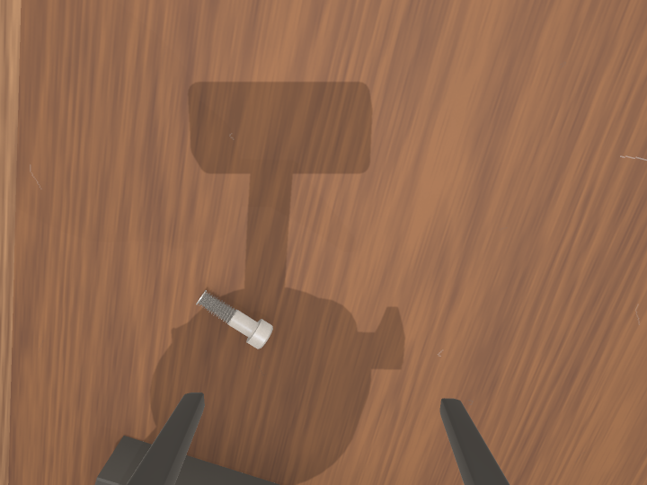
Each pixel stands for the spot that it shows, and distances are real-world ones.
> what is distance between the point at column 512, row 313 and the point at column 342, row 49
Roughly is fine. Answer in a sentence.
That's roughly 14 centimetres.
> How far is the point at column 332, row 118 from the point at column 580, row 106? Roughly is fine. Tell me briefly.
Somewhere around 10 centimetres.
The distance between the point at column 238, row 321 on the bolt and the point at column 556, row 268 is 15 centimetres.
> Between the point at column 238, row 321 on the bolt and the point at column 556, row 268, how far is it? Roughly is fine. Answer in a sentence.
The answer is 15 centimetres.
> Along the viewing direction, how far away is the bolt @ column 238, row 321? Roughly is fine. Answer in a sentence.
It's 20 centimetres away.
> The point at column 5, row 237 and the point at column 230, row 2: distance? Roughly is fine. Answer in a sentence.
It comes to 15 centimetres.
